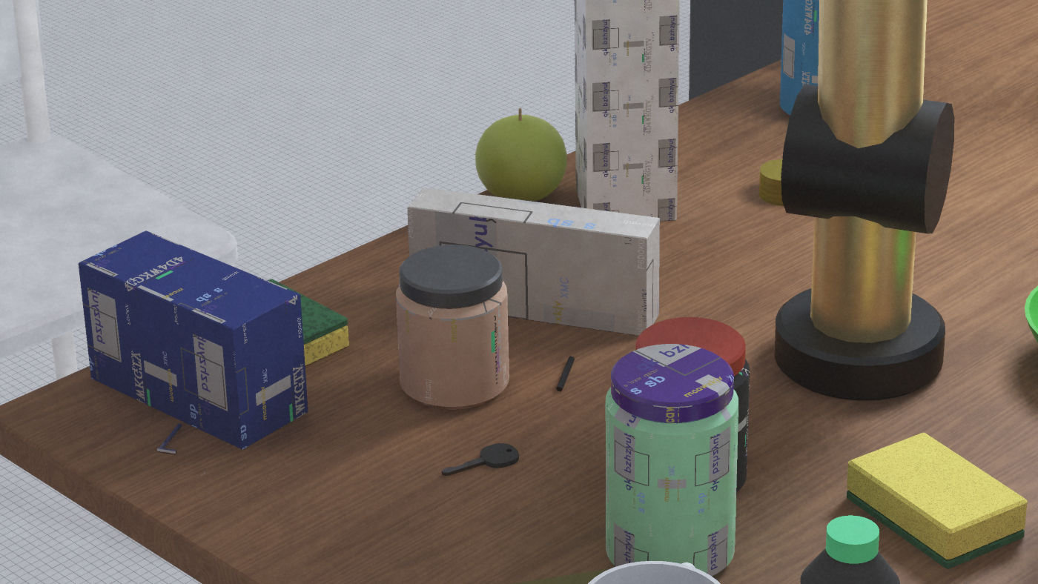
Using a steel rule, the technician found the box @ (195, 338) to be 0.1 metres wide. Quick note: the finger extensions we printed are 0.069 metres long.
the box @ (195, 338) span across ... 0.1 metres
